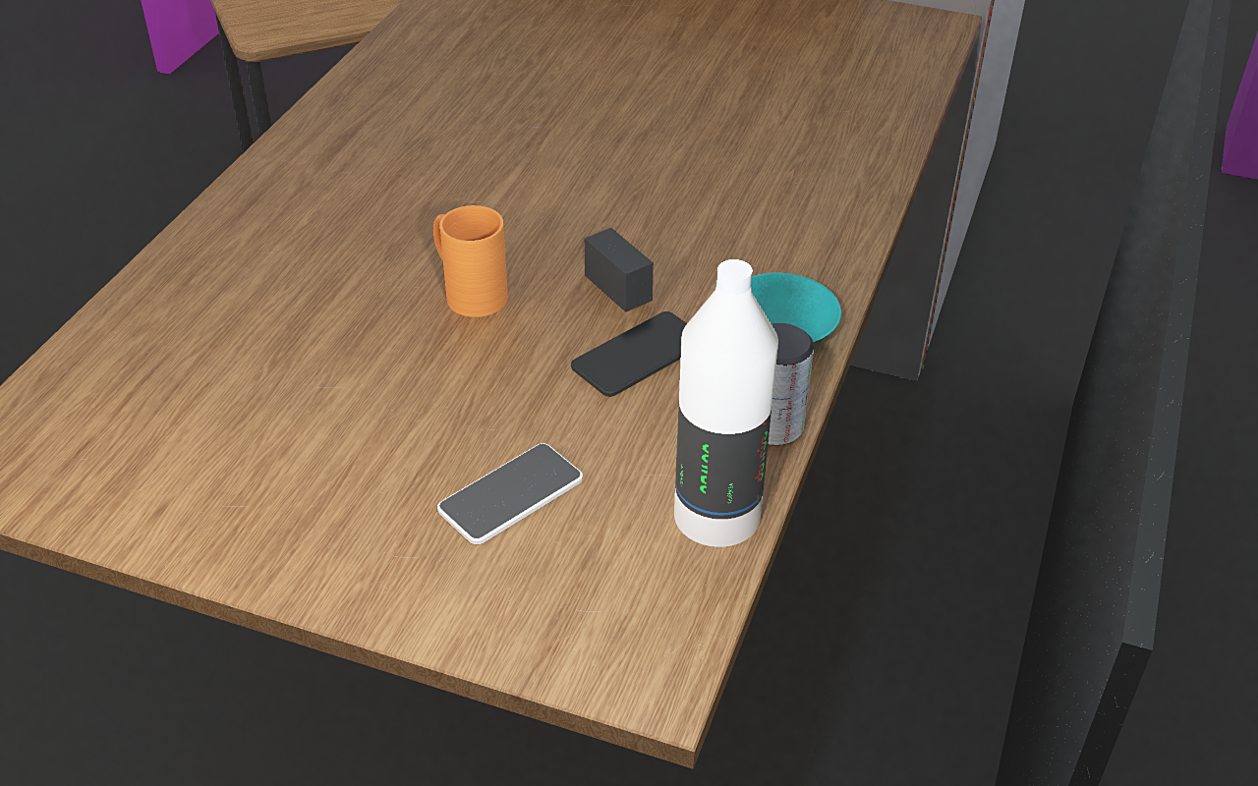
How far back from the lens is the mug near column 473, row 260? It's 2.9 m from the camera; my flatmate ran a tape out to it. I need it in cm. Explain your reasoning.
Depth ≈ 290.0 cm, as given
No estimate is needed, so the answer is 290.0 cm.
